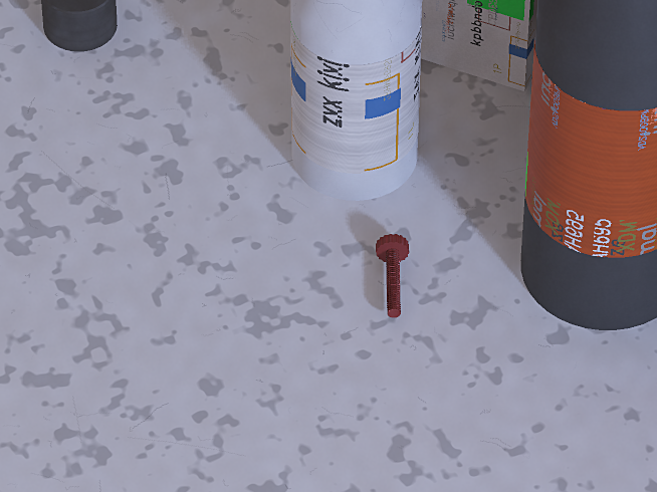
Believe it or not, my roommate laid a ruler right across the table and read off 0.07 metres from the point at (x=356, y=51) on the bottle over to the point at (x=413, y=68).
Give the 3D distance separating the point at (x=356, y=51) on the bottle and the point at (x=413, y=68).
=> 0.07 metres
